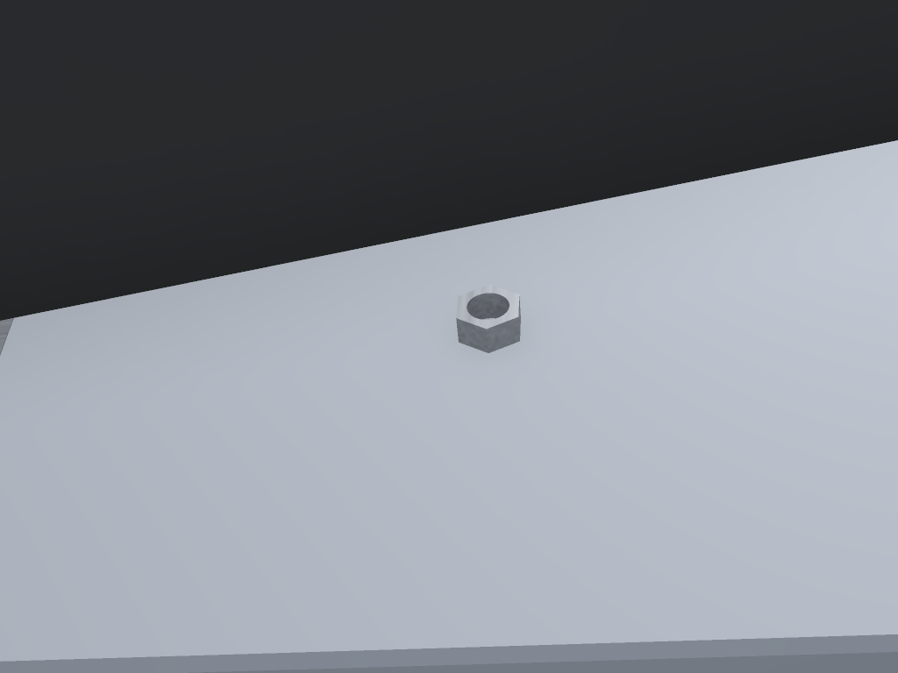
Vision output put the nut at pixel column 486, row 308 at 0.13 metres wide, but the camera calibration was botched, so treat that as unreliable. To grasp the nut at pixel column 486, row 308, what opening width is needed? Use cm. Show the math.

Depth ≈ 28.8 cm
Edge pixels: (456, 318), (520, 318)
Span in pixels = 520 − 456 = 64 px
Focal length ≈ 1410 px
Physical span = depth × span in pixels / focal length = 28.8 × 64 / 1410 = 1.3 cm
